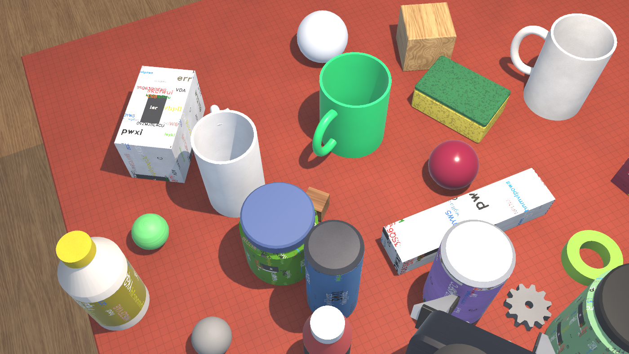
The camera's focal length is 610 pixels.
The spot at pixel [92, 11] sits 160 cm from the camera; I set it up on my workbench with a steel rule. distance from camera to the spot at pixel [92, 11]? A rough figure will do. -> 160 cm.
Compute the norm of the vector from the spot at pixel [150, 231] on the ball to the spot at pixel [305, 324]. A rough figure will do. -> 18 cm.
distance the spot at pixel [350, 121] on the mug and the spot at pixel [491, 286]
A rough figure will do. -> 21 cm.
